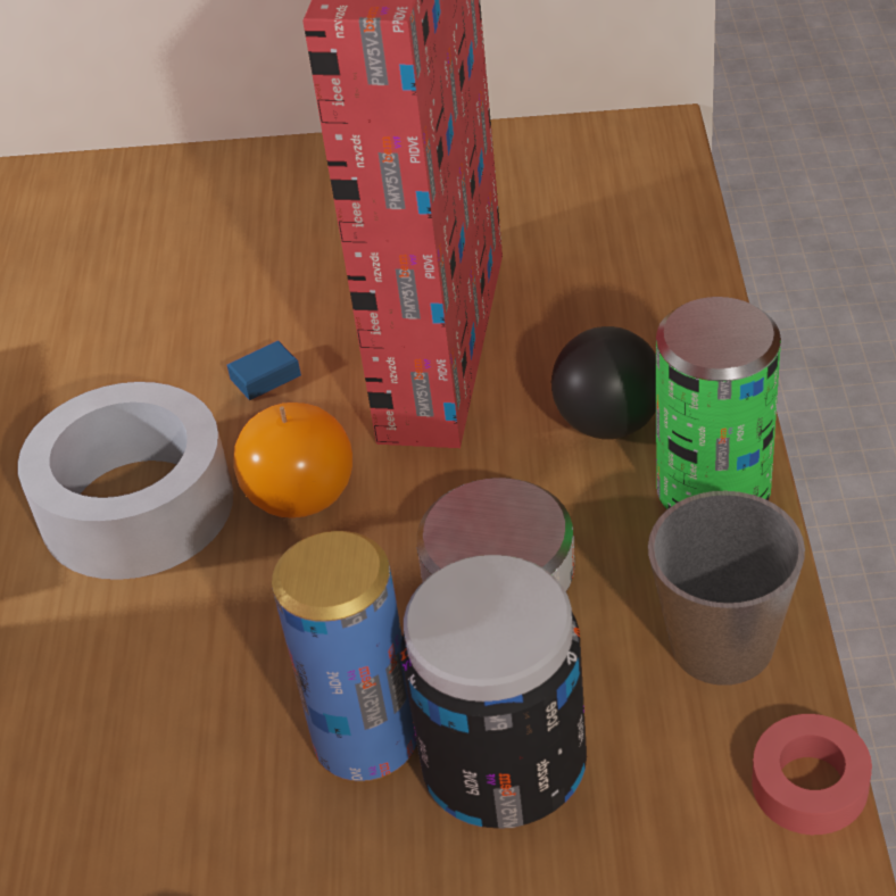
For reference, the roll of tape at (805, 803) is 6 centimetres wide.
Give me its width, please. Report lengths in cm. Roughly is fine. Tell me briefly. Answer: That's given as 6 centimetres.
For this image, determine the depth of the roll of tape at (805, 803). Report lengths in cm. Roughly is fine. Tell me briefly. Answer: The depth is 83 centimetres.
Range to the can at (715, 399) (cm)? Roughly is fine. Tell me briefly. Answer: The depth is 91 centimetres.
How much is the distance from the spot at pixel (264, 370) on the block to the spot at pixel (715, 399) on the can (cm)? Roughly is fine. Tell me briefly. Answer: It comes to 33 centimetres.
